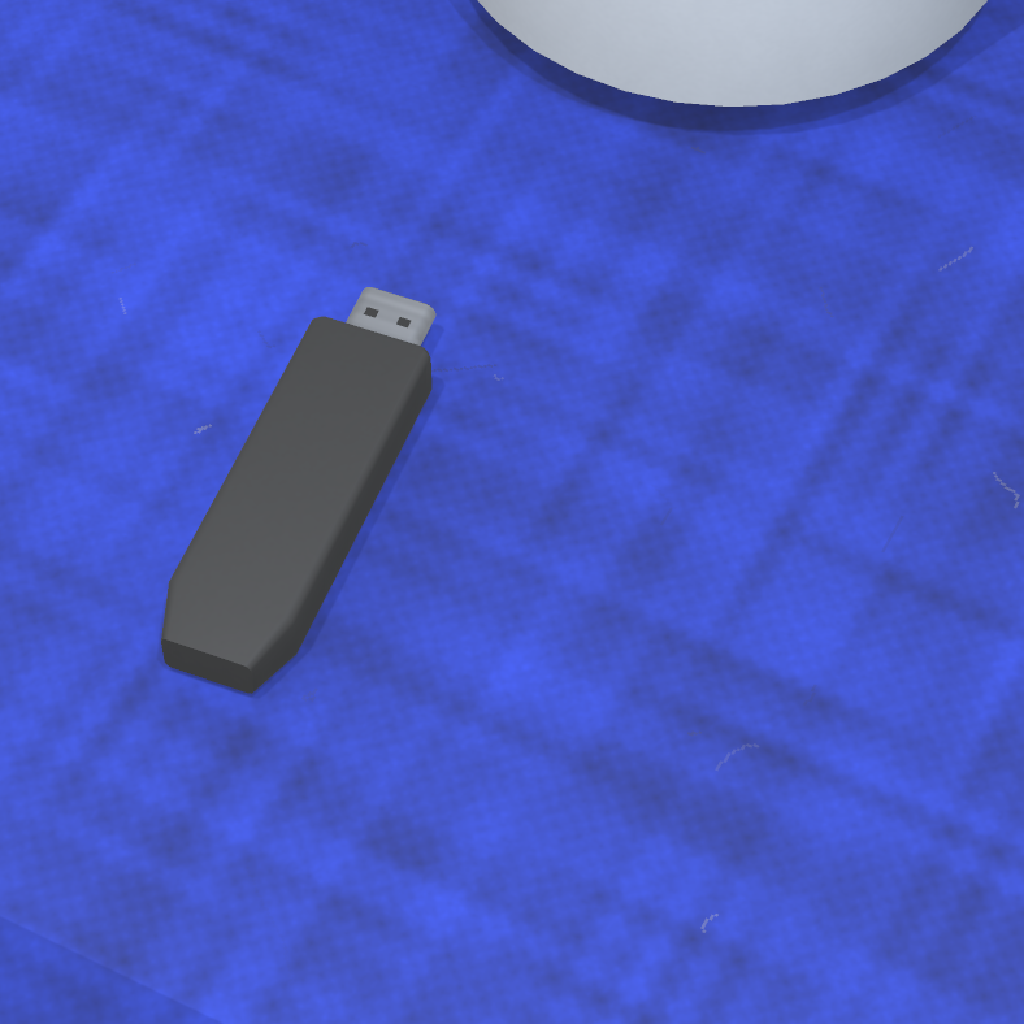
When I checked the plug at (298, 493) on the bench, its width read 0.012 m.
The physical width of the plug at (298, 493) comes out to 0.012 m.
